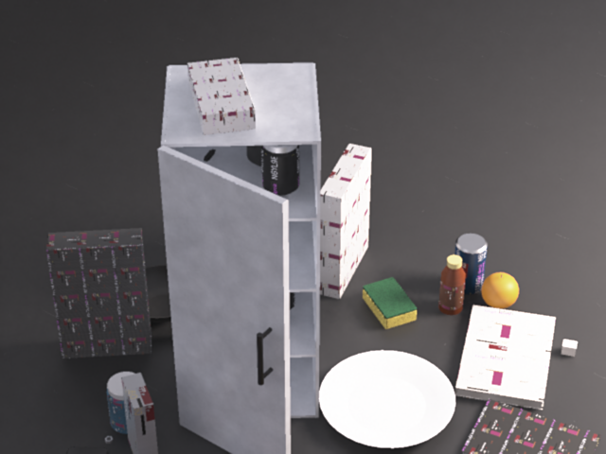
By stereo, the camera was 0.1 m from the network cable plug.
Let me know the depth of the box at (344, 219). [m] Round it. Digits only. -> 2.9
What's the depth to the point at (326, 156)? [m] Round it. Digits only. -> 3.4
